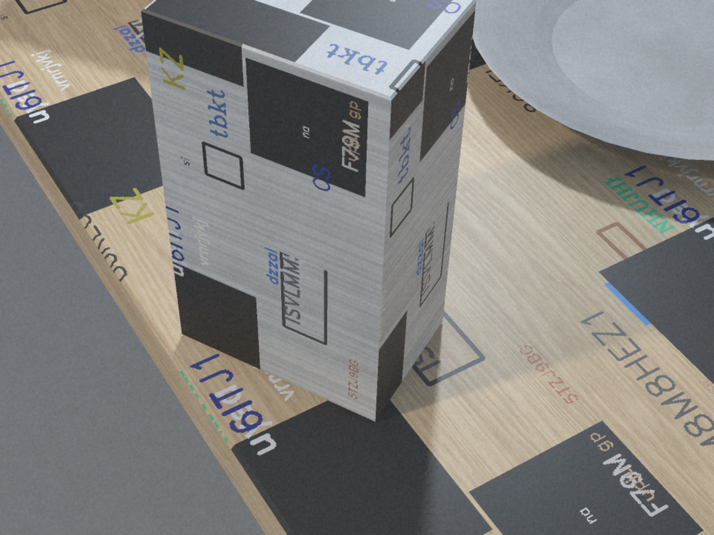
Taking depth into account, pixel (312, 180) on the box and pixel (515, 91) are 225 mm apart.
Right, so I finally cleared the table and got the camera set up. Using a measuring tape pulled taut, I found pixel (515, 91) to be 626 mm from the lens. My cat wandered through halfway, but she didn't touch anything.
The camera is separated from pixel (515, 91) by 626 mm.
